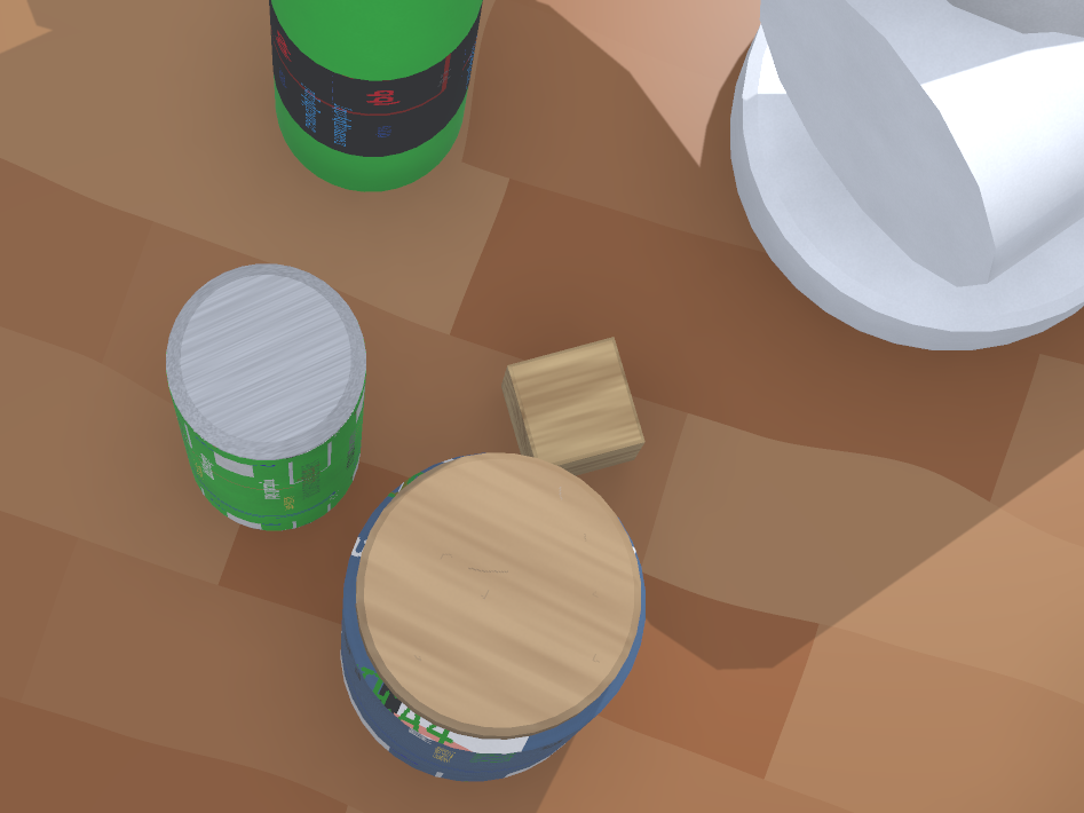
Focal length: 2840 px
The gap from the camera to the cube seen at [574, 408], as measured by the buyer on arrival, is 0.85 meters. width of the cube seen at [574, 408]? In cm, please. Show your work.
Distance = 85.0 cm (from the question)
Edges: (514, 428), (631, 395)
Size in the image = sqrt((631 - 514)**2 + (428 - 395)**2) = 122 px
True size = distance * size in the image / focal length = 85.0 * 122 / 2840 = 3.7 cm
